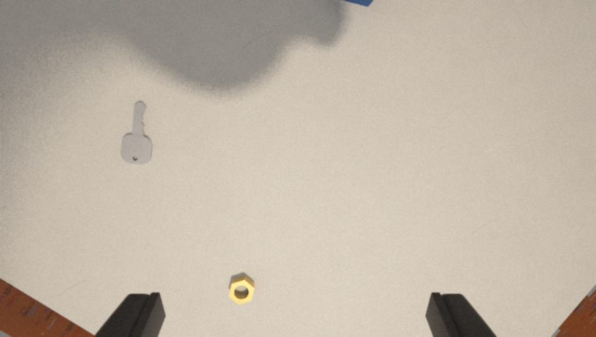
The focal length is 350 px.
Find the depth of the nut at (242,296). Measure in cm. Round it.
30 centimeters
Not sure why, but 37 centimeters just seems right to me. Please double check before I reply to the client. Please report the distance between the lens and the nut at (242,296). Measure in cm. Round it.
30 centimeters
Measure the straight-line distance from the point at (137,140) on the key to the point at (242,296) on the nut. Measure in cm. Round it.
16 centimeters
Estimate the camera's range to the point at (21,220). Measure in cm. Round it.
28 centimeters
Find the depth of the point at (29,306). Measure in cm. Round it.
117 centimeters
